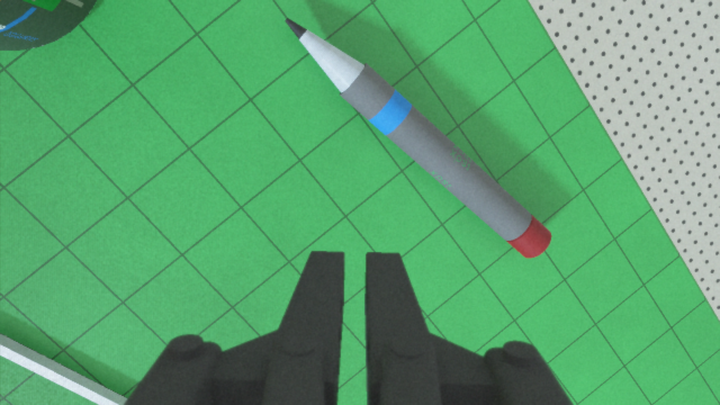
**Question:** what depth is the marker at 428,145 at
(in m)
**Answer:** Roughly 0.194 meters.

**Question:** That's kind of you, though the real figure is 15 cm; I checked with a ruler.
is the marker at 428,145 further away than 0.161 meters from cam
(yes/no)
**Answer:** no

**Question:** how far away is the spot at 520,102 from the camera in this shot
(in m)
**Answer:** 0.165 meters.

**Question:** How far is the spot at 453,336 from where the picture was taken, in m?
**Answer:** 0.178 meters.

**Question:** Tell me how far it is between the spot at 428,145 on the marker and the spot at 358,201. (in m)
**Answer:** 0.028 meters

